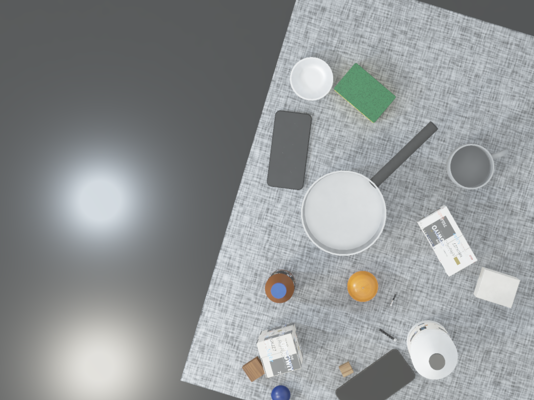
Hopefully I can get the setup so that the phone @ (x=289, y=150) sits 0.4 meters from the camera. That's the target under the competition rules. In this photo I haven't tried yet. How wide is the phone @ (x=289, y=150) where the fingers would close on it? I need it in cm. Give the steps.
Distance ≈ 327.1 cm
Opposite edges: (271, 147), (307, 152)
Apparent size = sqrt((307 - 271)^2 + (152 - 147)^2) = 36 px
Focal length ≈ 1600 px
True size = distance * apparent size / focal length = 327.1 * 36 / 1600 = 7.4 cm
